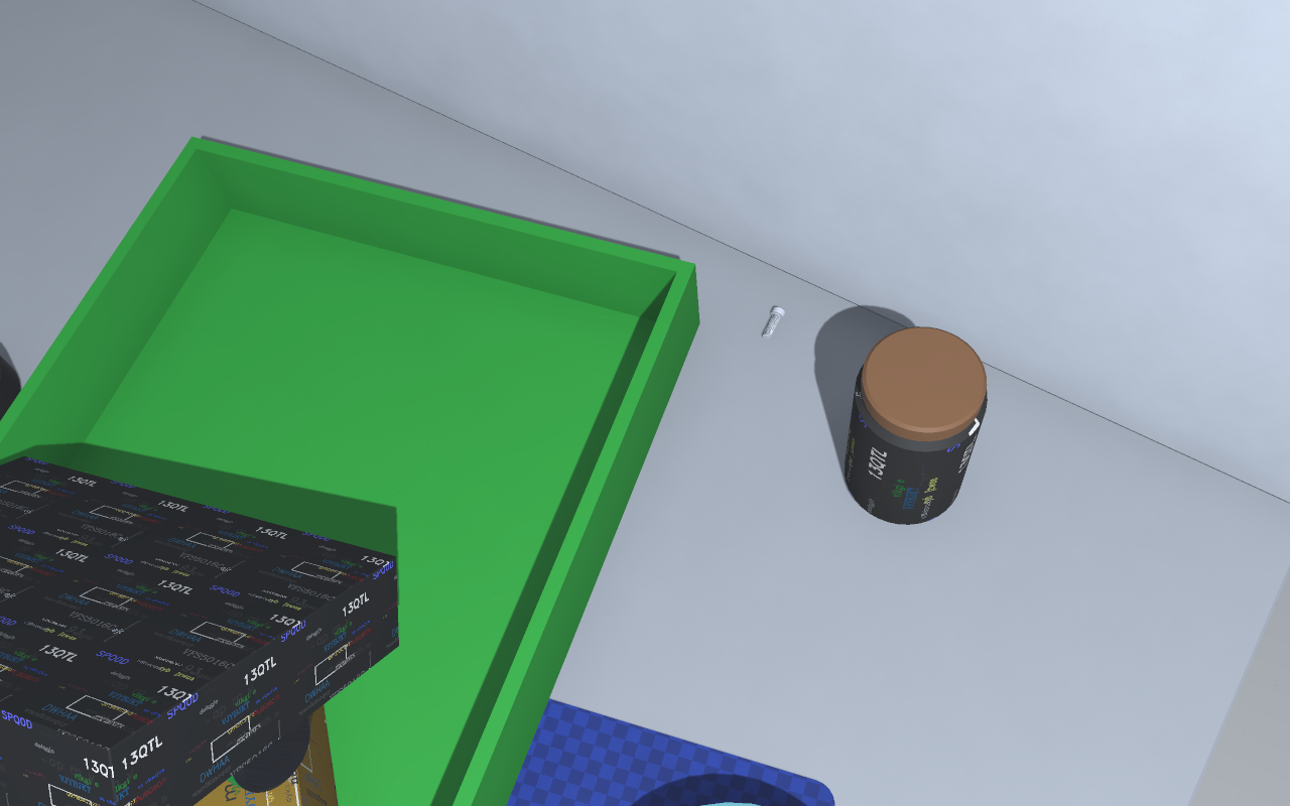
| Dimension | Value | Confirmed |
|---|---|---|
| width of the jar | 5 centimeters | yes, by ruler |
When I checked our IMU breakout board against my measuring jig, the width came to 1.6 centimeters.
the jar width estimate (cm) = 5
